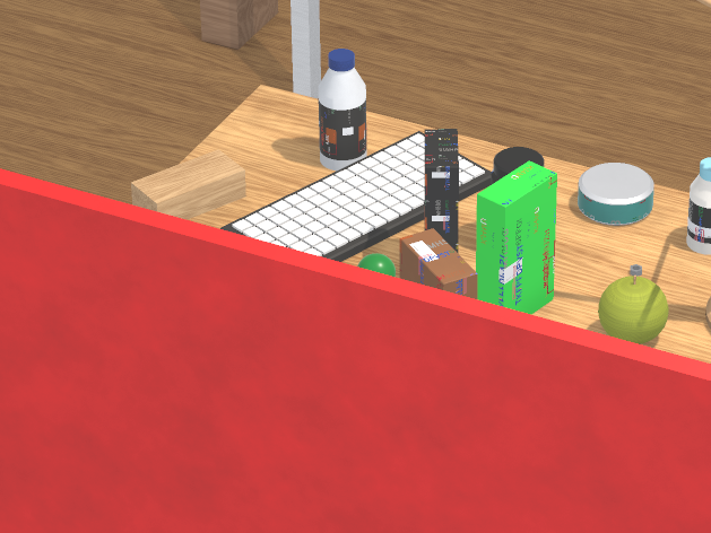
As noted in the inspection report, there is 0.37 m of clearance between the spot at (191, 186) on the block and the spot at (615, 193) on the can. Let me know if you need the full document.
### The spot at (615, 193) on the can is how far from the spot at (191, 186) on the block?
0.37 m

